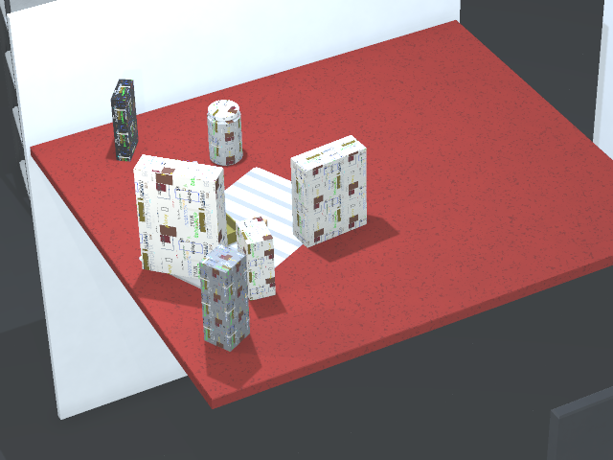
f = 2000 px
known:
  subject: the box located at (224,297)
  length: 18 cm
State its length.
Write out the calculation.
Actual span ≈ 18.0 cm, as given
No estimate is needed, so the answer is 18.0 cm.
